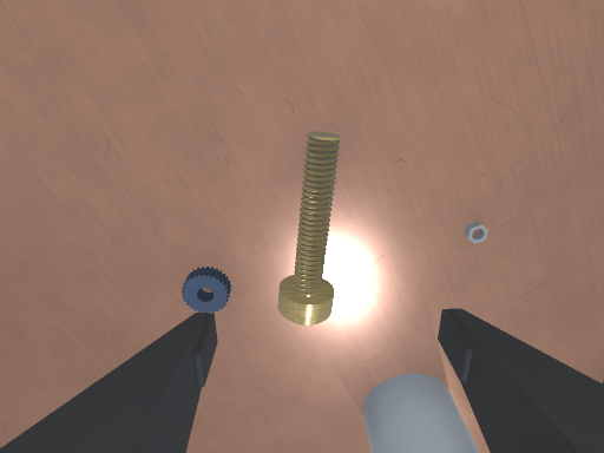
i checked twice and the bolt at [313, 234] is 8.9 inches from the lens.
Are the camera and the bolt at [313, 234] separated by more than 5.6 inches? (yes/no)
yes
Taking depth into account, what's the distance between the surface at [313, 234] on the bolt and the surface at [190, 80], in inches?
4.6 inches
